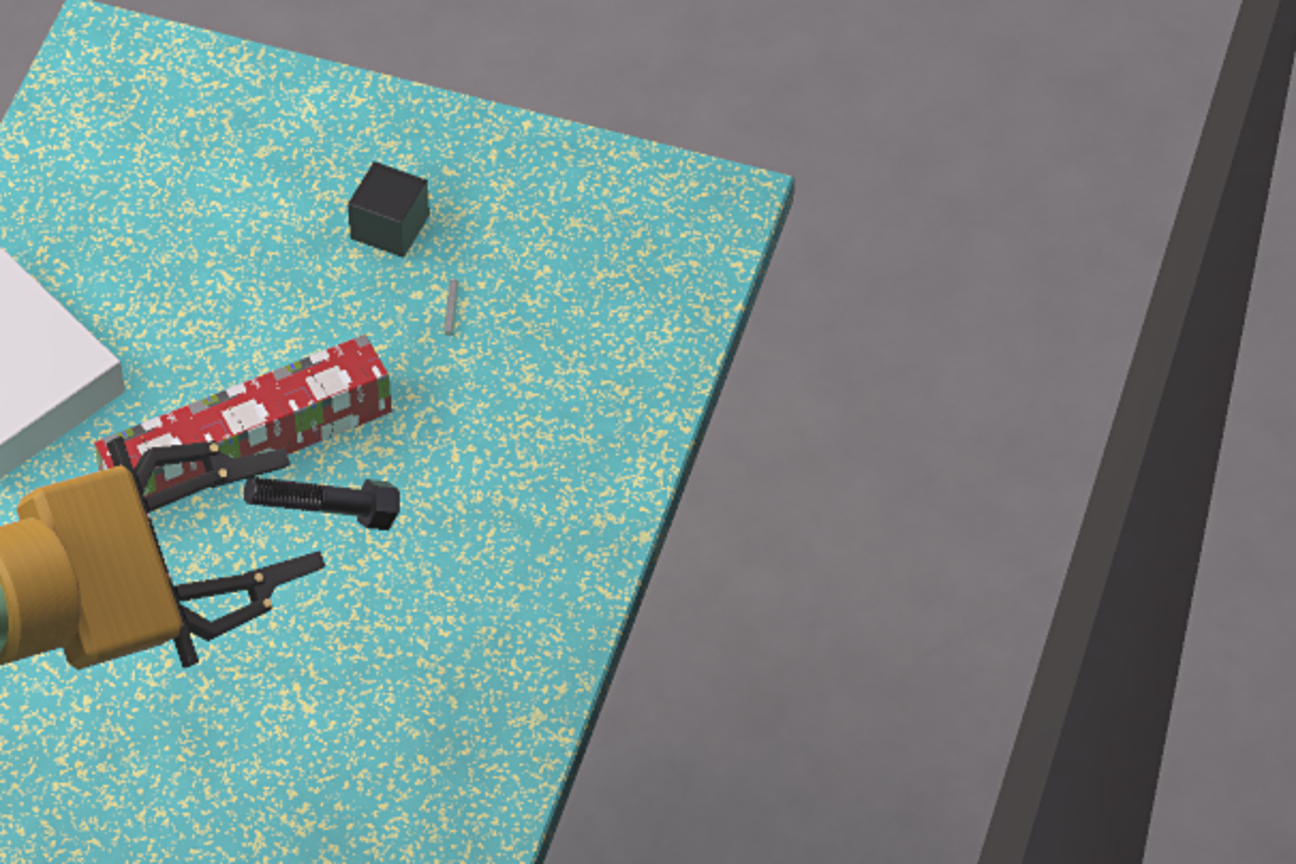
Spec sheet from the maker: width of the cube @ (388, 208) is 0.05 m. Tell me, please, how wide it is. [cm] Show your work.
Physical size ≈ 5.0 cm, as given
No estimate is needed, so the answer is 5.0 cm.
